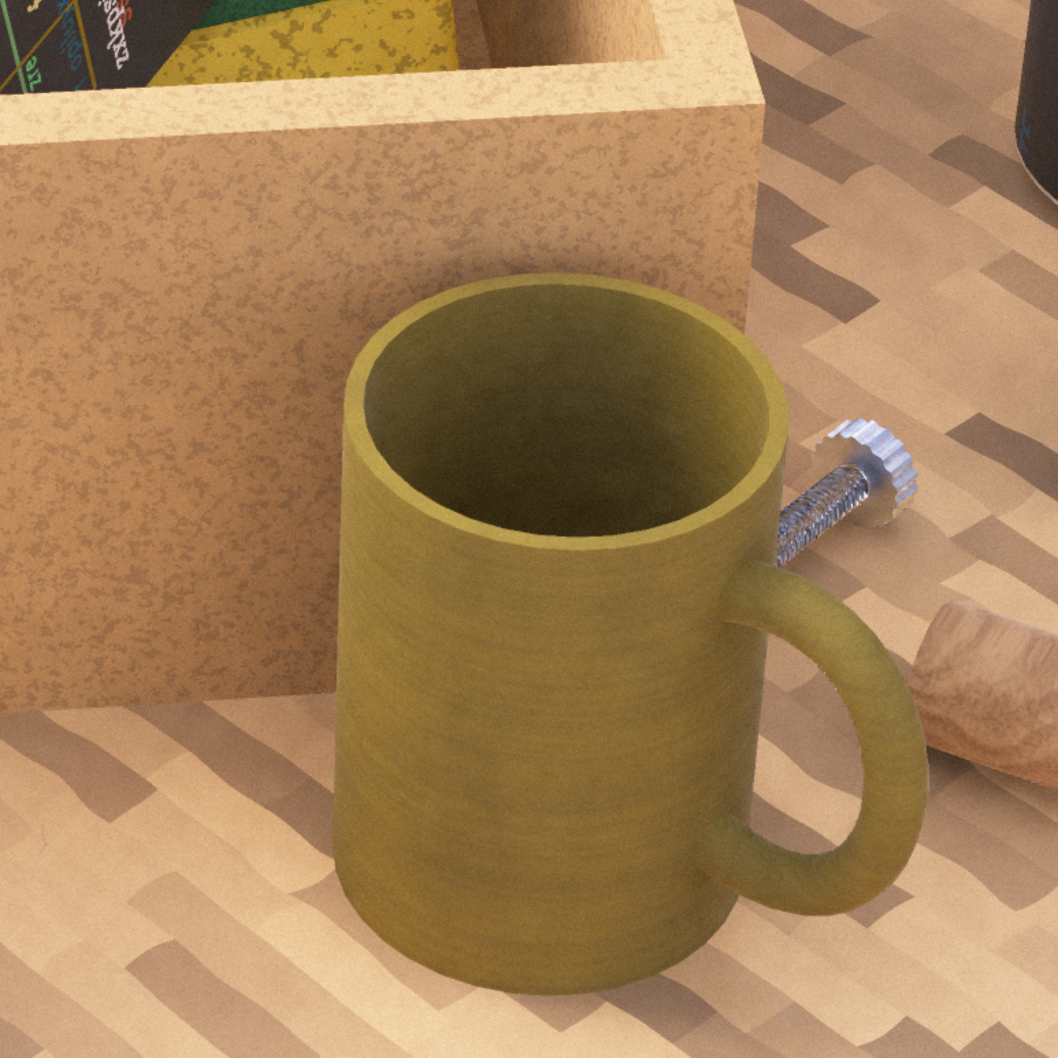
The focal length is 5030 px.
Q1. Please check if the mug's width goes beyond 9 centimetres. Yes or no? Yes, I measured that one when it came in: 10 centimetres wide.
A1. Yes.

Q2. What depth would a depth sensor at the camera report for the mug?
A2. 87 centimetres.

